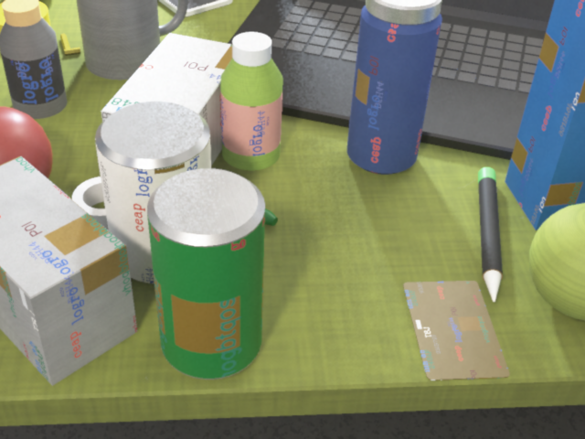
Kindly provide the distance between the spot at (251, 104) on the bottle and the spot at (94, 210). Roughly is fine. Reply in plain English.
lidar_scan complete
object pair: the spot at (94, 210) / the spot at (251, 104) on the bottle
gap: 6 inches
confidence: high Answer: Straight-line distance, the spot at (251, 104) on the bottle to the spot at (94, 210): 6 inches.
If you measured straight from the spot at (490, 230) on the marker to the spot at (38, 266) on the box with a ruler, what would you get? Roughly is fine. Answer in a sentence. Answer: Measured in 3D, the distance from the spot at (490, 230) on the marker to the spot at (38, 266) on the box is 13 inches.
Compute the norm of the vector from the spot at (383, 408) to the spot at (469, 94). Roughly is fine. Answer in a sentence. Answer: Measured in 3D, the distance from the spot at (383, 408) to the spot at (469, 94) is 14 inches.
